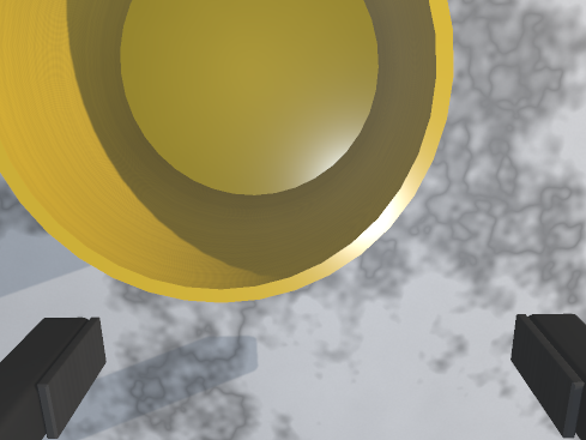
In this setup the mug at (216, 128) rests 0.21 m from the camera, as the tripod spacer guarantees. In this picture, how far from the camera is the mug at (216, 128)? 0.21 m
